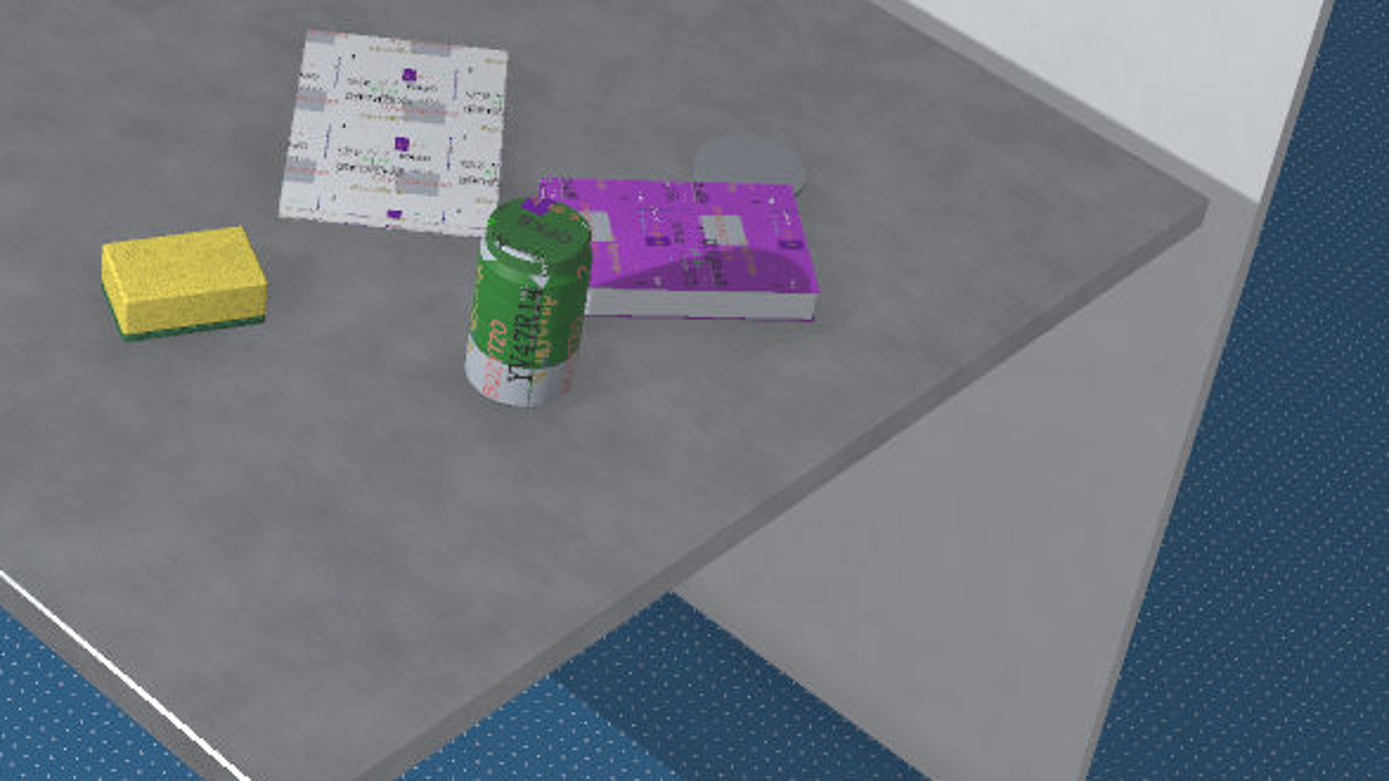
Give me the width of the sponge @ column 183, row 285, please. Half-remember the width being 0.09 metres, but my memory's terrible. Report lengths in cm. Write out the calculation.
Depth ≈ 207.6 cm
Edge pixels: (177, 236), (191, 332)
Size in pixels = √((191 − 177)² + (332 − 236)²) = 97 px
Focal length ≈ 3050 px
True size = depth × size in pixels / focal length = 207.6 × 97 / 3050 = 6.6 cm
